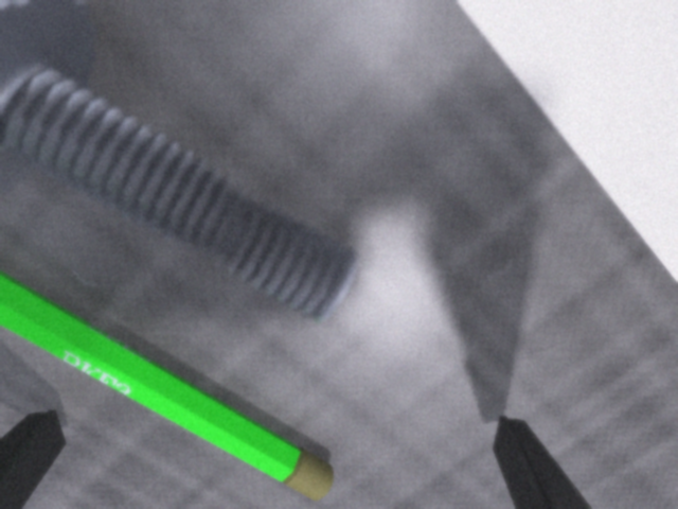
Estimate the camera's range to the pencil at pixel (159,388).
0.079m.

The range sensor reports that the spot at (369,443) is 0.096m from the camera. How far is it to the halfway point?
0.048m.

